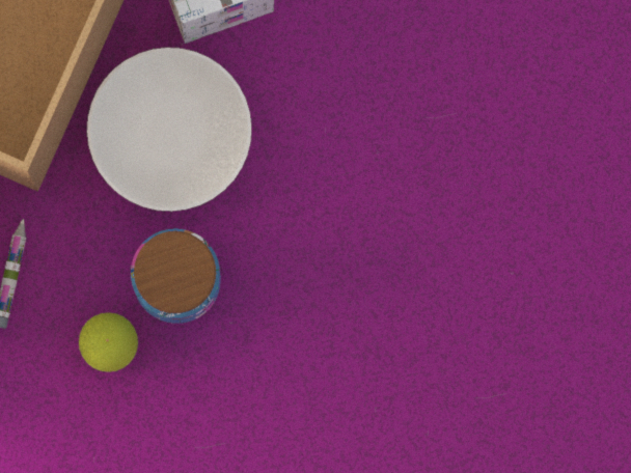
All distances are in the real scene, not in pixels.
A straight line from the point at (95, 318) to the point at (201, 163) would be 0.2 meters long.
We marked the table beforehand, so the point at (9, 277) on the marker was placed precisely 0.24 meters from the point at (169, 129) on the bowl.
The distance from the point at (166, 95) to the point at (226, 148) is 0.09 meters.
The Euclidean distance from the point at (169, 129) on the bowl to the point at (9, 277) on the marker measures 0.24 meters.
